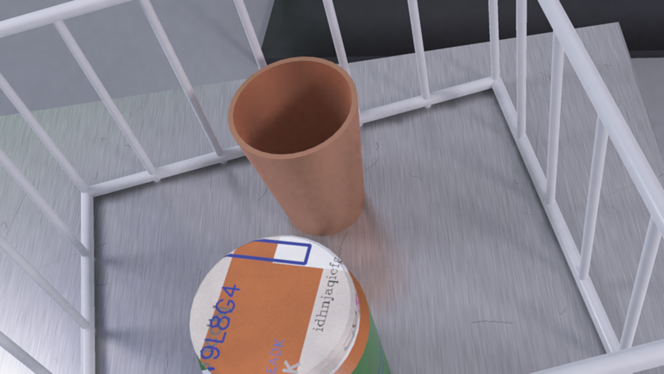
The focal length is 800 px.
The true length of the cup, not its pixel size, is 10.6 cm.
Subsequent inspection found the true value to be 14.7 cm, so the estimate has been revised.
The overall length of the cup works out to 14.7 cm.
